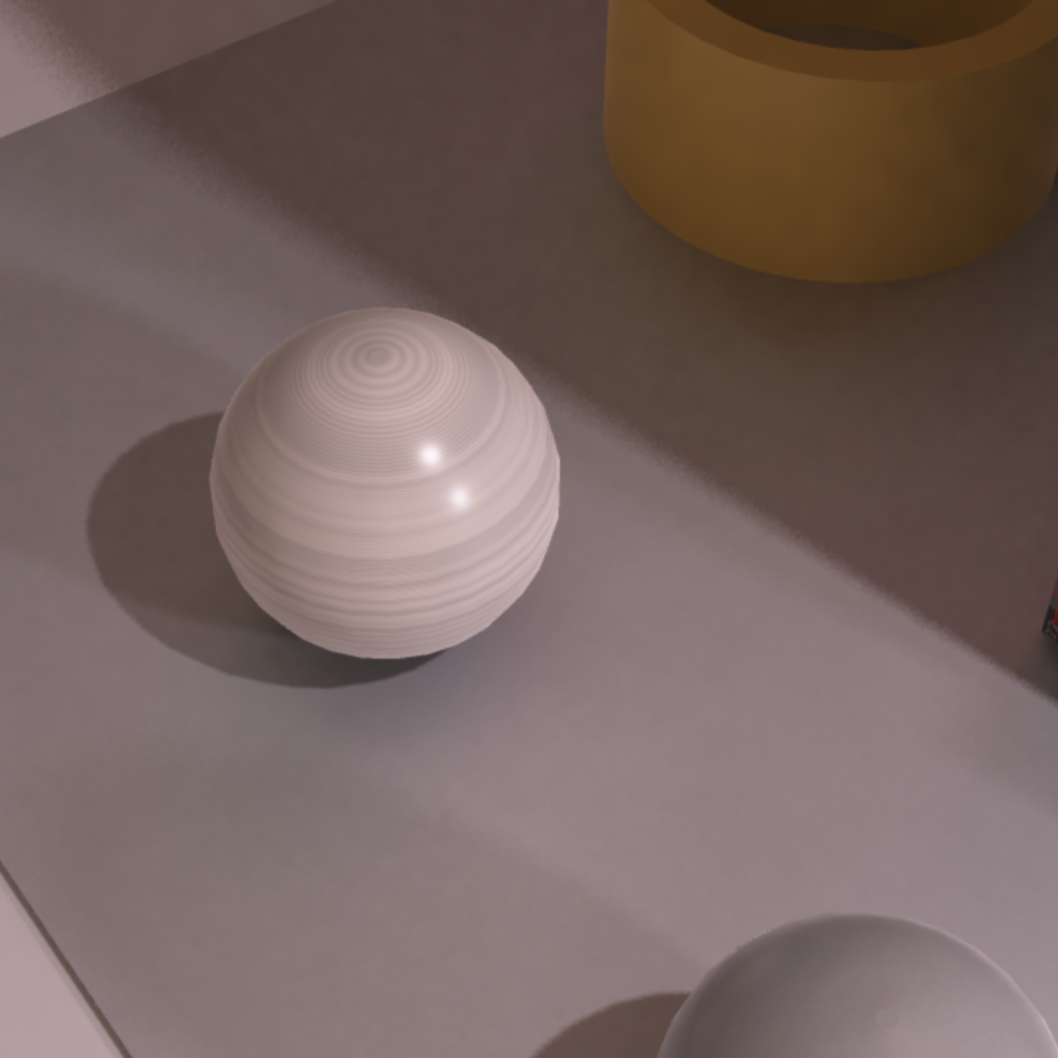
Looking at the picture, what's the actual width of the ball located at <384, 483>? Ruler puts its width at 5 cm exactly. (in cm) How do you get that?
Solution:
Real span ≈ 5.0 cm (from the question)
No estimate is needed, so the answer is 5.0 cm.
